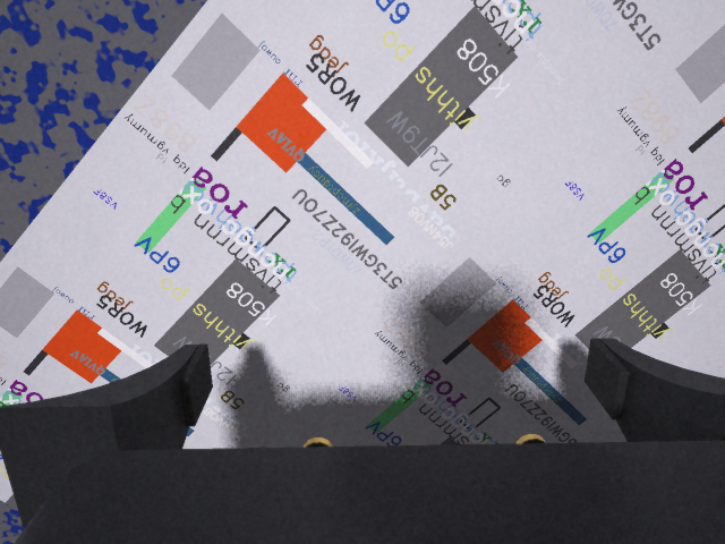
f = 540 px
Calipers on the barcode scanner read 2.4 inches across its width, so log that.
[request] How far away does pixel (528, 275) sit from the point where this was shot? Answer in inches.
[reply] 6.9
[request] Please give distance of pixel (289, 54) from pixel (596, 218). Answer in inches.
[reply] 4.1
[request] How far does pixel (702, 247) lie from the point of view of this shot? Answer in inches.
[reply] 6.8
